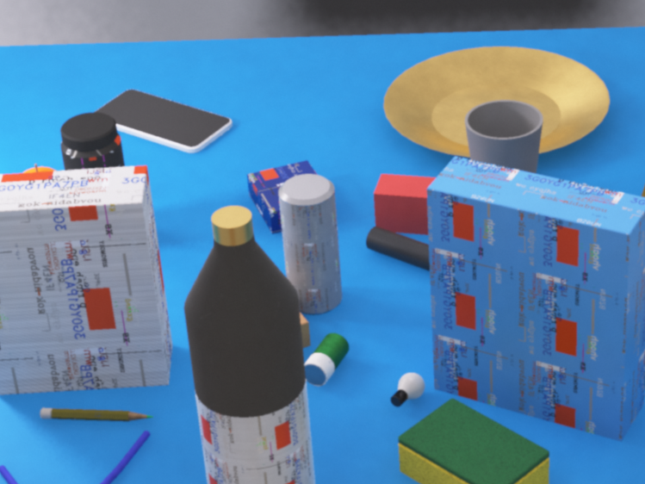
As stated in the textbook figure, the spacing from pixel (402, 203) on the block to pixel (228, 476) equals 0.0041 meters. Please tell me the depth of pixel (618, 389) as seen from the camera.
1.51 meters.
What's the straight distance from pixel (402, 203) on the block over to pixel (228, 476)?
Roughly 0.5 meters. The 0.0041 meters figure must have the wrong number or unit.
